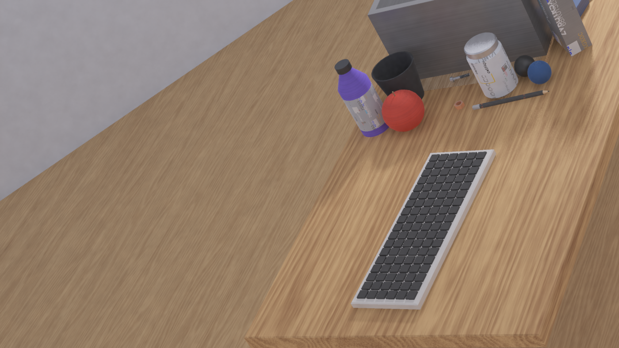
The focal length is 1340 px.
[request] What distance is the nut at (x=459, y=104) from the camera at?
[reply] 2.47 metres
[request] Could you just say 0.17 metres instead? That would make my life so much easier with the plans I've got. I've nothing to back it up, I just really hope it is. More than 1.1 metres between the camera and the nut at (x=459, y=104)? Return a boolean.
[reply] true
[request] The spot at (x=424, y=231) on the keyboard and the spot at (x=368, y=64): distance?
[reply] 2.3 metres
